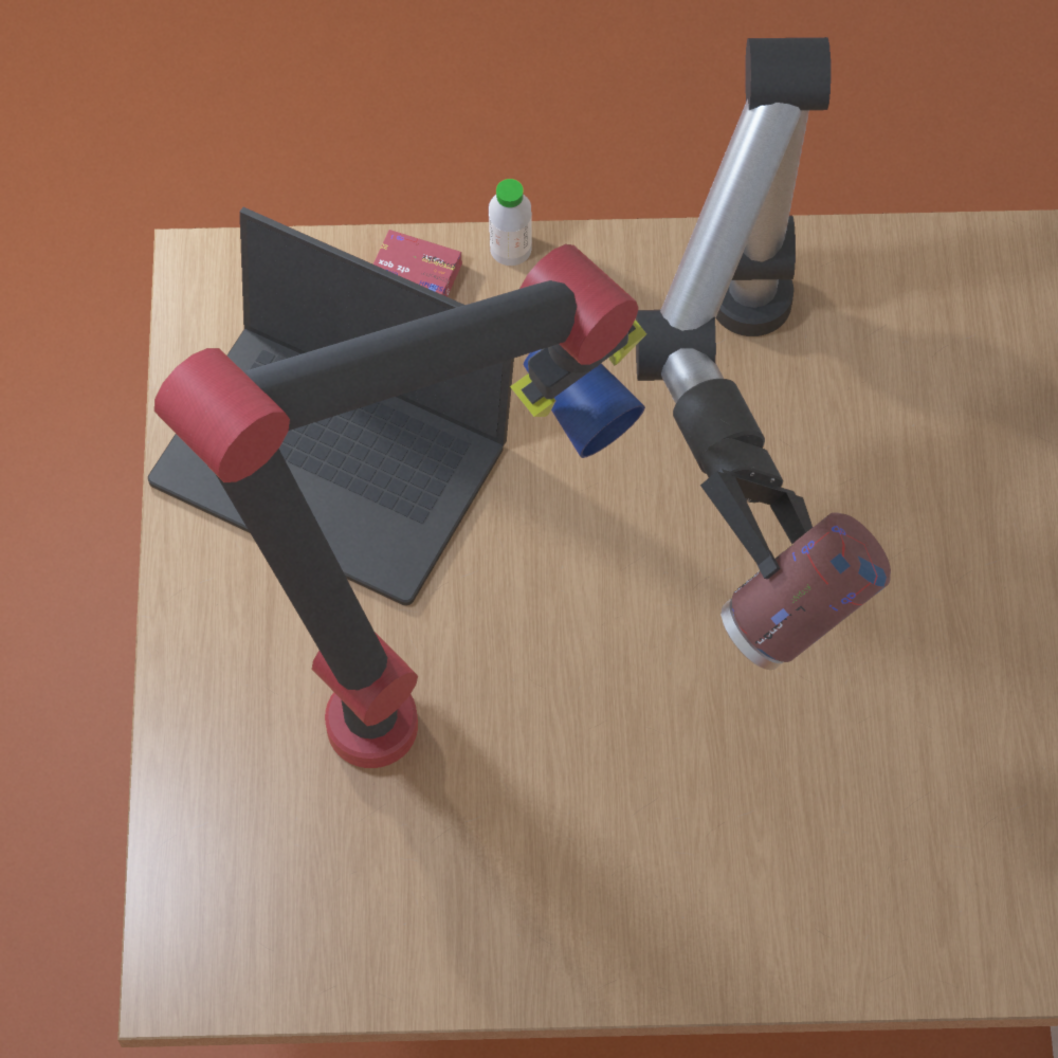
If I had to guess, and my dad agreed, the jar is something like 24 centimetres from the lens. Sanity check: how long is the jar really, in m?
0.17 metres
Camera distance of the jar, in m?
2.6 metres
